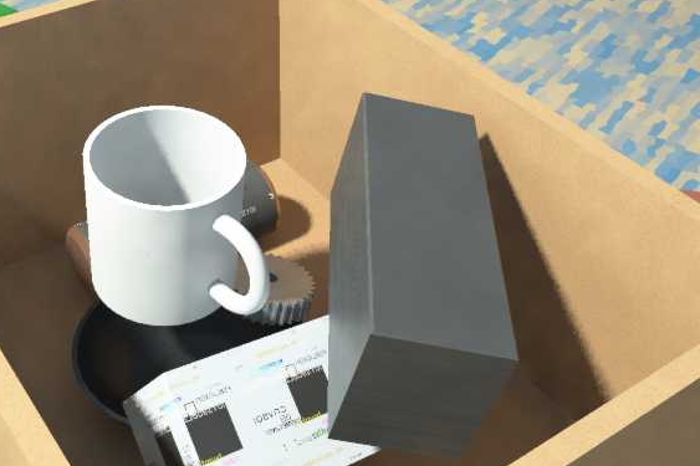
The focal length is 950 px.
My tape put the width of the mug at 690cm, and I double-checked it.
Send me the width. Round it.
About 8cm, going by the photo. Is 690cm a typo?
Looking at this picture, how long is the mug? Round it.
12cm
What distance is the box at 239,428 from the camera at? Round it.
42cm
